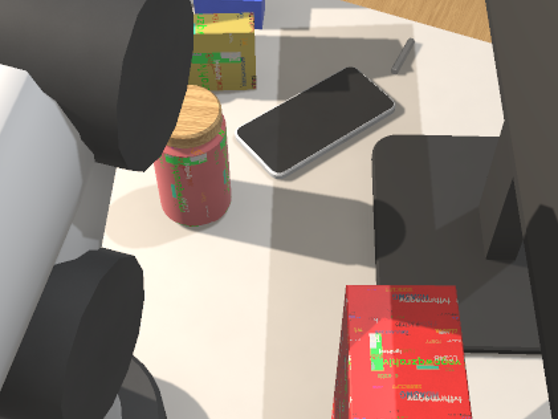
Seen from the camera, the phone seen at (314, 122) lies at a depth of 32.4 inches.
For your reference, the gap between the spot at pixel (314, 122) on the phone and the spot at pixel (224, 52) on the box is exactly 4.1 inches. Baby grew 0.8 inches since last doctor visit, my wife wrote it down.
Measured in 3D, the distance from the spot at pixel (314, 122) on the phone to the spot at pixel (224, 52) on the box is 4.1 inches.
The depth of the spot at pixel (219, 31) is 31.2 inches.
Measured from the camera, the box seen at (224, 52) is 31.9 inches away.
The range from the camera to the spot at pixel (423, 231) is 29.1 inches.
